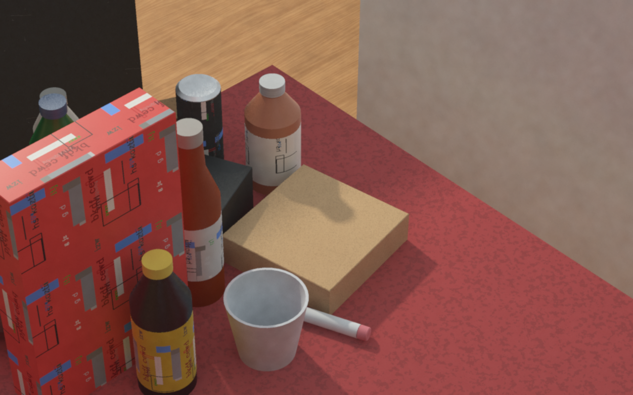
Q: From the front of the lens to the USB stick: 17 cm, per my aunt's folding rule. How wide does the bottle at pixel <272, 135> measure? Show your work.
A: Distance from the camera: about 173.6 cm
Opposite edges: (245, 134), (300, 134)
Size in pixels = 300 - 245 = 55 px
Focal length: about 1480 px
True size = distance from the camera * size in pixels / focal length = 173.6 * 55 / 1480 = 6.5 cm
